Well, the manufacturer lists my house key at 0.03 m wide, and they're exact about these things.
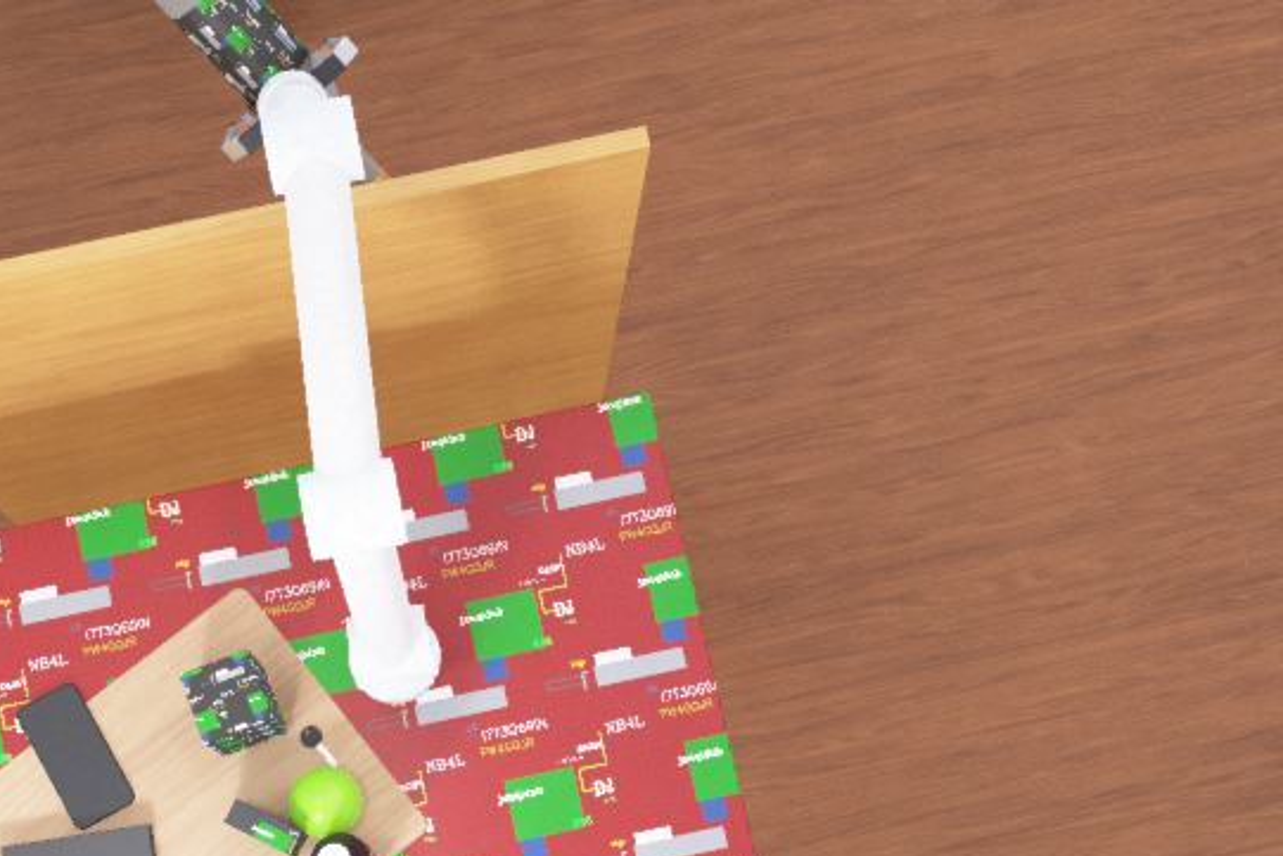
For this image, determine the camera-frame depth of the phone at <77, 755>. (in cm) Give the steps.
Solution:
True span ~ 7.1 cm
Edge pixels: (45, 772), (106, 739)
Span in pixels = sqrt((106 - 45)**2 + (772 - 739)**2) = 69 px
Focal length ~ 2510 px
Distance from the camera = focal length * true span / span in pixels = 2510 * 7.1 / 69 = 258.3 cm
